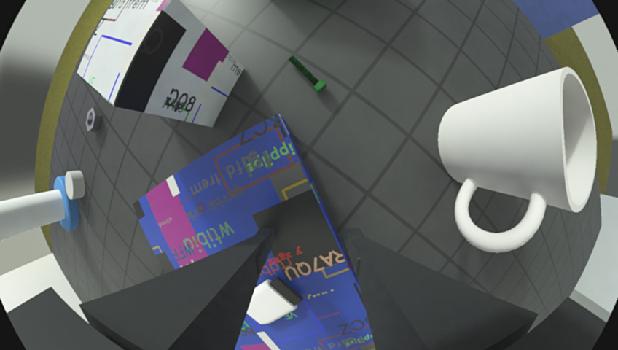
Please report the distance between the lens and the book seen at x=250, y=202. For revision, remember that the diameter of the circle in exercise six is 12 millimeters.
about 127 millimeters
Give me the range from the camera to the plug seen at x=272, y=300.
about 124 millimeters
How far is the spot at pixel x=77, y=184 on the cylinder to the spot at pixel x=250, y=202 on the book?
about 272 millimeters
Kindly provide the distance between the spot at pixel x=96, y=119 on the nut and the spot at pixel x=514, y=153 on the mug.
about 353 millimeters
